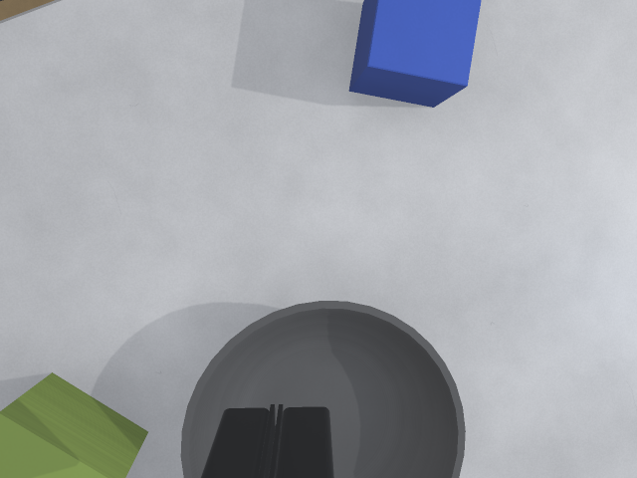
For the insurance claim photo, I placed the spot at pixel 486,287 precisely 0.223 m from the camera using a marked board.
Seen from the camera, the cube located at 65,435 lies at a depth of 0.171 m.
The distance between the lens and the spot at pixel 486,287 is 0.223 m.
